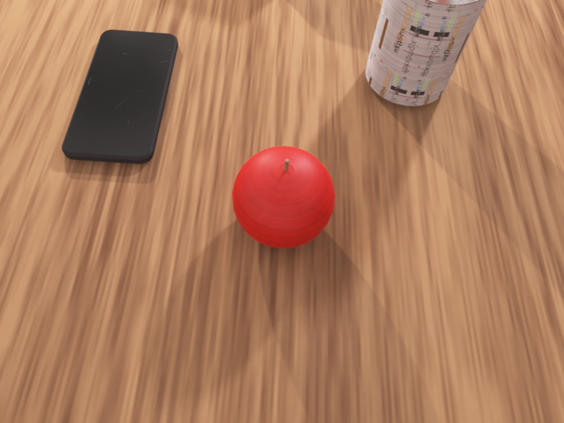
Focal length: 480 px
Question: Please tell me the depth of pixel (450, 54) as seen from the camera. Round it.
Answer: 38 cm.

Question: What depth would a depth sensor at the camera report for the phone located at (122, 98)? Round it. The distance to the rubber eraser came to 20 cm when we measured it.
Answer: 41 cm.

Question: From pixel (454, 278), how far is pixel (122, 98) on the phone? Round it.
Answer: 30 cm.

